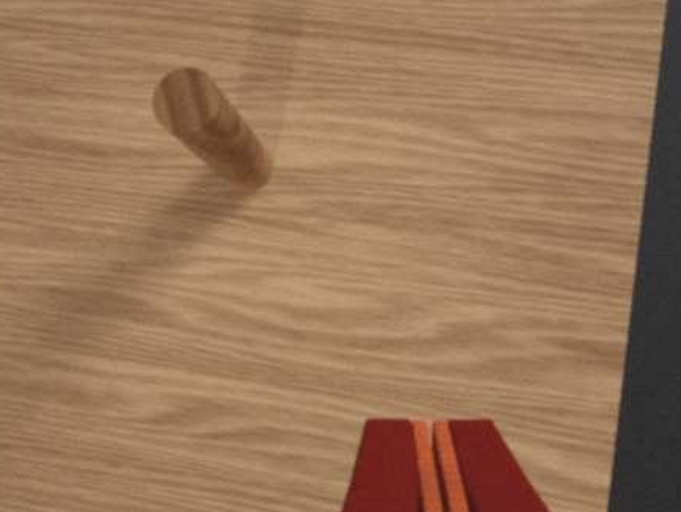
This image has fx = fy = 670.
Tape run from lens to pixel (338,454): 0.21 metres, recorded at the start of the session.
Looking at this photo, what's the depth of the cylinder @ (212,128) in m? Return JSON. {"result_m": 0.172}
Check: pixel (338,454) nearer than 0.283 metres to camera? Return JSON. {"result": true}
